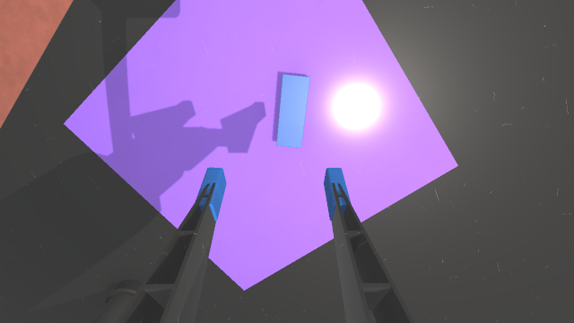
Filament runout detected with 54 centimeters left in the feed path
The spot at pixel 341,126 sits 32 centimeters from the camera.
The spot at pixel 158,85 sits 31.1 centimeters from the camera.
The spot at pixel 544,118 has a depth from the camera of 30.8 centimeters.
